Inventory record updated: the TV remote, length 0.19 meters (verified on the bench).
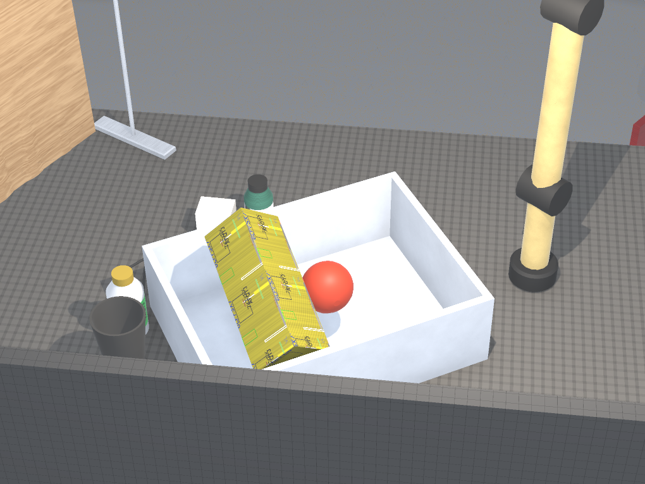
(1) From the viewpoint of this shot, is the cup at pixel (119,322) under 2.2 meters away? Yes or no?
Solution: yes
